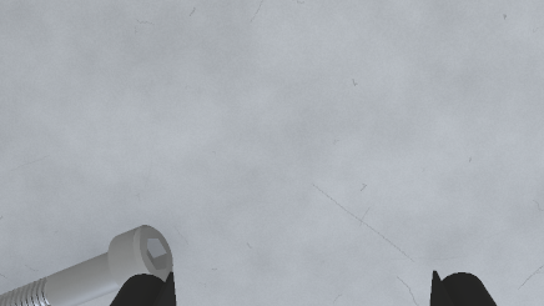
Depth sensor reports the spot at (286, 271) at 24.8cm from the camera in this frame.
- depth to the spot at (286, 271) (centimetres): 24.8
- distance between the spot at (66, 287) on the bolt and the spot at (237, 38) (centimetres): 14.6
